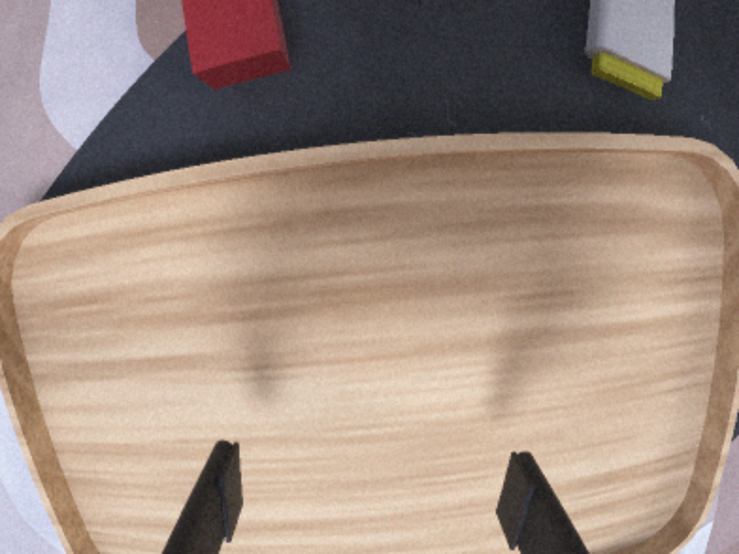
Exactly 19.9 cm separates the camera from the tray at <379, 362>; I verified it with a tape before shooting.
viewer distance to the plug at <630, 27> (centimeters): 16.4
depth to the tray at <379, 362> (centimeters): 19.9
